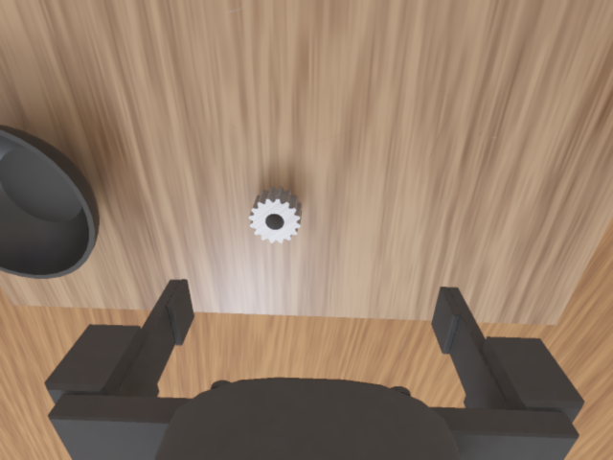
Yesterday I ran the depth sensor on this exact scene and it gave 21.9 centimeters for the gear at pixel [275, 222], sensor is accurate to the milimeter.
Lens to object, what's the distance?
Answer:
21.9 centimeters.
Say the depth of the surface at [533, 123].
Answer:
18.9 centimeters.
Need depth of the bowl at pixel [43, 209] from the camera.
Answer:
22.8 centimeters.
